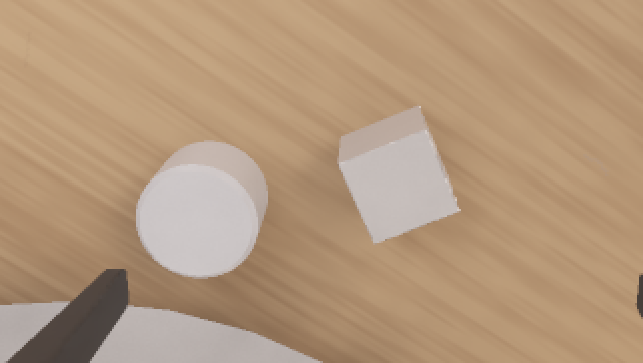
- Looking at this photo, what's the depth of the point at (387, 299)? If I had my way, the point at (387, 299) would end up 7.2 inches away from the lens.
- 7.8 inches
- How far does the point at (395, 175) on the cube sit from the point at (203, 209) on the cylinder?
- 1.8 inches
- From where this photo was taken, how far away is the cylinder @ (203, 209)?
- 6.7 inches
